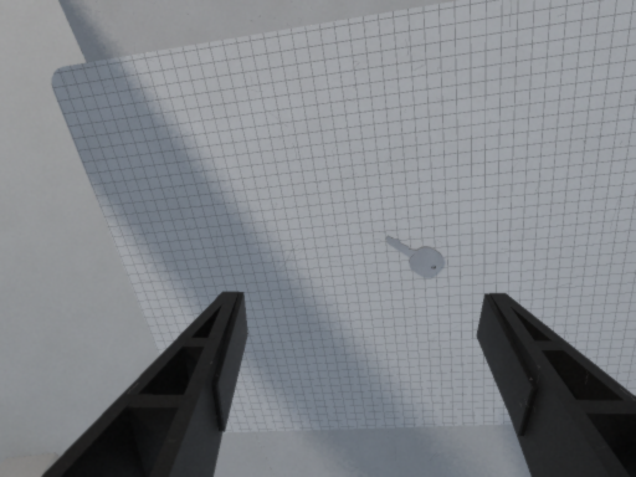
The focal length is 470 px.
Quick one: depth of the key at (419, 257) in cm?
37.7 cm
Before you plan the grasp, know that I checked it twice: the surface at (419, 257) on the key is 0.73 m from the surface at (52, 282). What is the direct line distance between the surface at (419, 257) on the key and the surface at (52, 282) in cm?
73 cm
